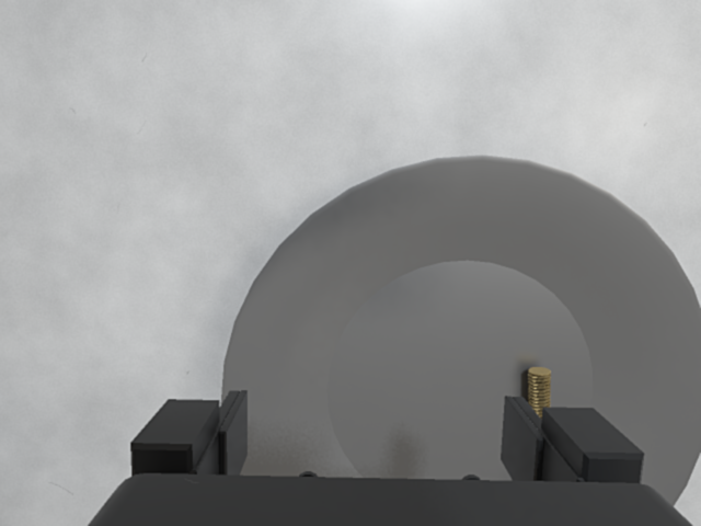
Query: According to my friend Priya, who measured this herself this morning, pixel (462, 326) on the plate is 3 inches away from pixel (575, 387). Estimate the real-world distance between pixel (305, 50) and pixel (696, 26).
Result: About 8.1 inches.
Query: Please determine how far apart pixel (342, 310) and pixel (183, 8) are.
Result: About 7.1 inches.
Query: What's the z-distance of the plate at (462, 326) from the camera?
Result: About 11.4 inches.
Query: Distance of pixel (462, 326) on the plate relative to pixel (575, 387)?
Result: 3 inches.
